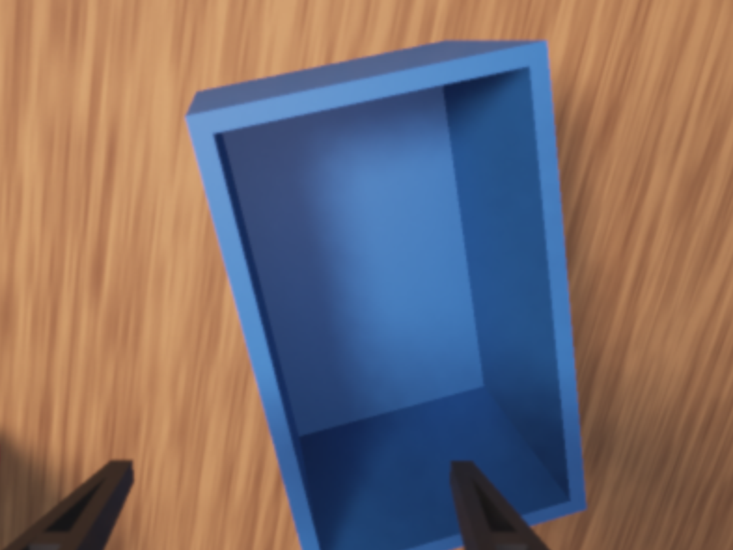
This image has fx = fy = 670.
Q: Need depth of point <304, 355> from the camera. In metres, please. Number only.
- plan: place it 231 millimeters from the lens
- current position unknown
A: 0.285
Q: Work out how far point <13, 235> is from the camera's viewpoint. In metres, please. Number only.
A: 0.248
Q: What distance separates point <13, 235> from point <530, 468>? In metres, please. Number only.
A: 0.21
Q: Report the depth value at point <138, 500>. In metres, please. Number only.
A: 0.295
